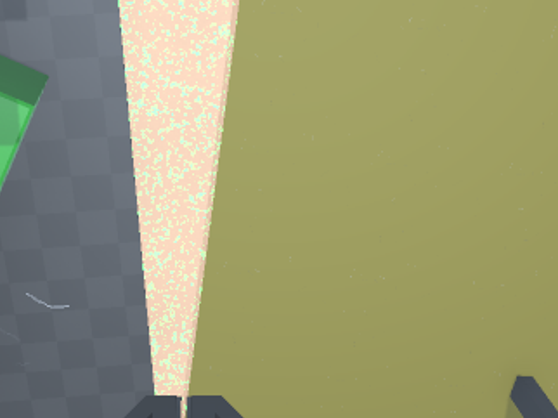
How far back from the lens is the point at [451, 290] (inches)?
The distance between the lens and the point at [451, 290] is 57 in.
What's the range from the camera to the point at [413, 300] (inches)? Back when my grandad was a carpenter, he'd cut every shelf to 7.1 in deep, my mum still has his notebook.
Relative to the camera, the point at [413, 300] sits at a depth of 56.9 in.
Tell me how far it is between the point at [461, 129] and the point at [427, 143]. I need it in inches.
Measured point to point, the point at [461, 129] and the point at [427, 143] are 2.6 in apart.
